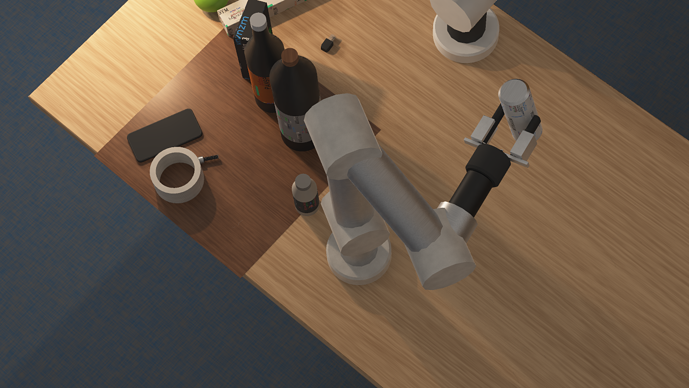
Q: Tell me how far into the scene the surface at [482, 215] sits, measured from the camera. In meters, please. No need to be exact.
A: 2.8 meters
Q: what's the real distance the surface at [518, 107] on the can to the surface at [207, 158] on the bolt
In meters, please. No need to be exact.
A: 0.7 meters
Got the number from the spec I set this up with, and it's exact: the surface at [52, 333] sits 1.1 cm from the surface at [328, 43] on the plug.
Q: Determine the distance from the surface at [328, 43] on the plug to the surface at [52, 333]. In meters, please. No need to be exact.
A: That 1.1 cm doesn't fit this picture. I'd estimate 1.1 meters.
